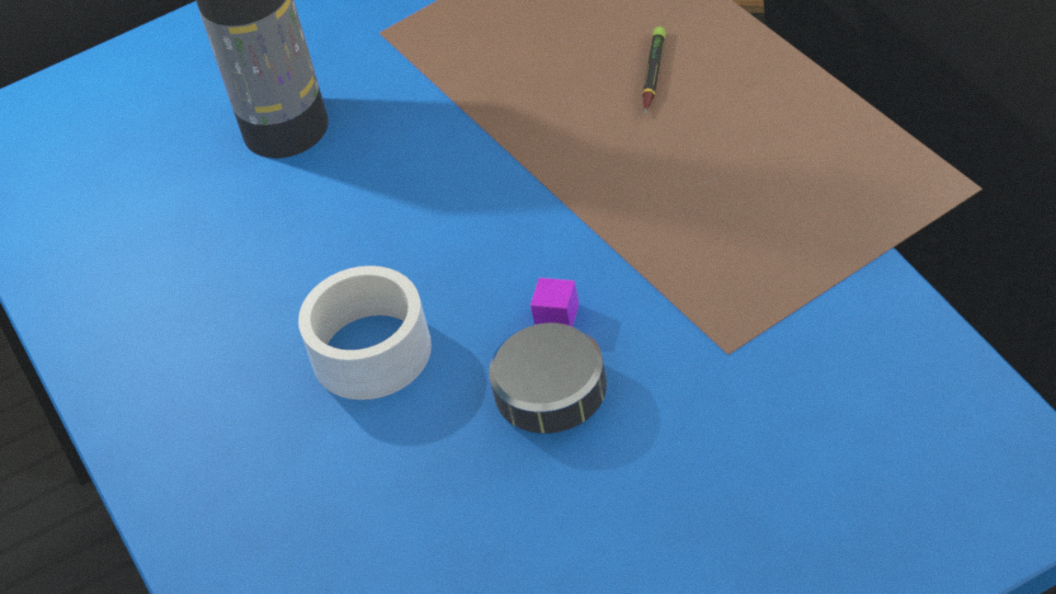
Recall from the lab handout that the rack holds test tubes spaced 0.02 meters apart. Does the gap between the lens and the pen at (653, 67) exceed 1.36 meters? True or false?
True
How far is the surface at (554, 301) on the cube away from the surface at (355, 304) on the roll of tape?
0.16 meters
